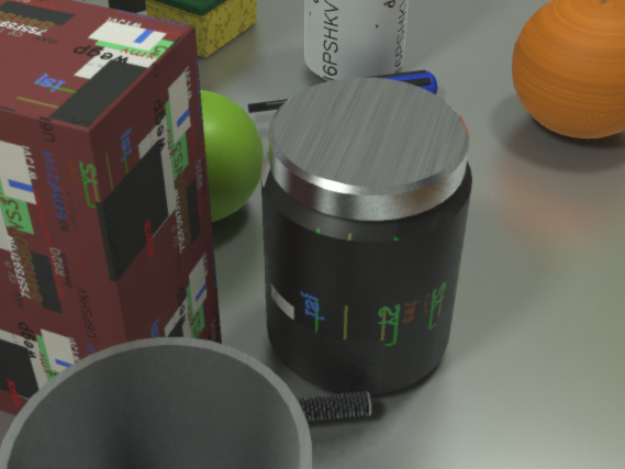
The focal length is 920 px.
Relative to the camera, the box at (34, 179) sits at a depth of 10.7 inches.
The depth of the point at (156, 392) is 10.6 inches.
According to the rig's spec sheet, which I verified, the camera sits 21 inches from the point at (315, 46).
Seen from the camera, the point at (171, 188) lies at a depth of 12 inches.
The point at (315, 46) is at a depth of 21 inches.
